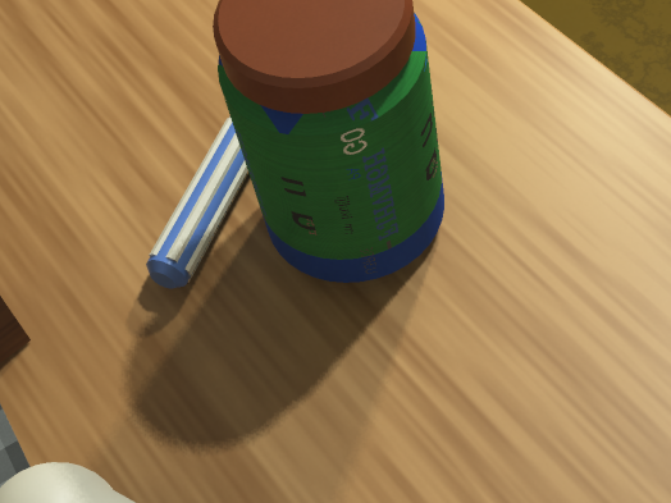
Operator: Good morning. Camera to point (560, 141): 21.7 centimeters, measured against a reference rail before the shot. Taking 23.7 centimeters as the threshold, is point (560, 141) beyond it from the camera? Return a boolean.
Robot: false
